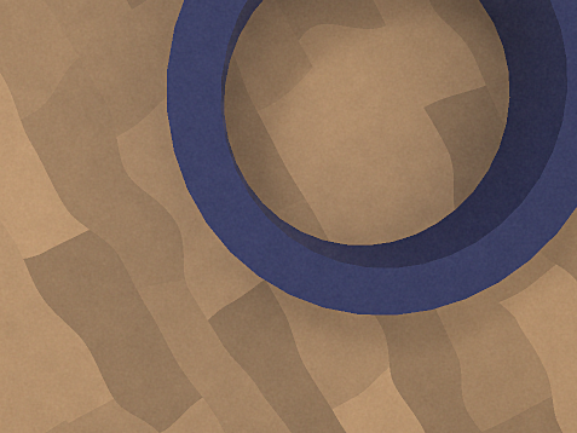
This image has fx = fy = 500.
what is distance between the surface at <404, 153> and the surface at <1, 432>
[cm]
14

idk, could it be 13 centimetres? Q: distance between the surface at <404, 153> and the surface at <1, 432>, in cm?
14

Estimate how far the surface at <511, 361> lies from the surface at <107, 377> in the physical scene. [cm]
12

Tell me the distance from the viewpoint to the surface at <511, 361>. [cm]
15

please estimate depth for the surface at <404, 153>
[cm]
14

